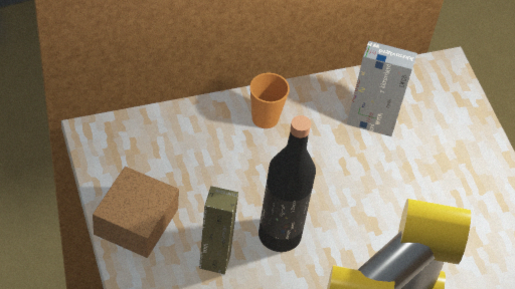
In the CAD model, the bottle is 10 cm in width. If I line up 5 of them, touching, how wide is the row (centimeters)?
It works out to 50 cm.

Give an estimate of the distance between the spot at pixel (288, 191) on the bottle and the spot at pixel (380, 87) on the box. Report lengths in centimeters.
Straight line: 45 cm.

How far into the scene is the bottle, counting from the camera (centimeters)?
243 cm.

